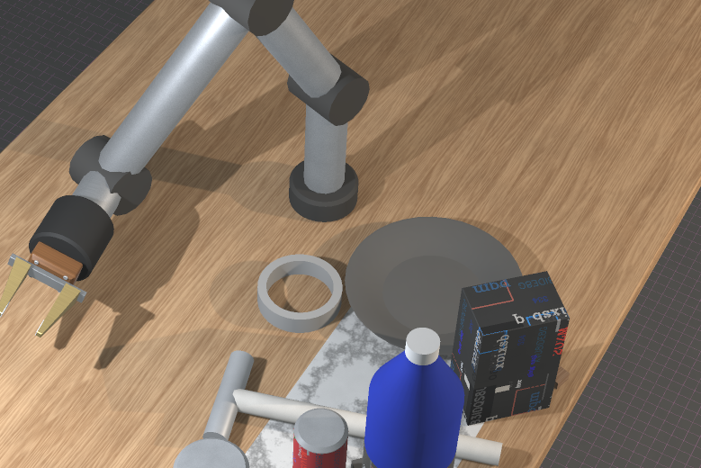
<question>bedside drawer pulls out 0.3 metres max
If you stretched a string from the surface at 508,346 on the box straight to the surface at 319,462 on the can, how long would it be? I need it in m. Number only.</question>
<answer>0.23</answer>
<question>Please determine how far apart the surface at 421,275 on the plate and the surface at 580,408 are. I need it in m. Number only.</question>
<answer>0.96</answer>
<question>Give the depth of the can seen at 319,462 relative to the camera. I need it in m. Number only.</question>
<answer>1.59</answer>
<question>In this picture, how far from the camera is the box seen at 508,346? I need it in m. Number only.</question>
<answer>1.67</answer>
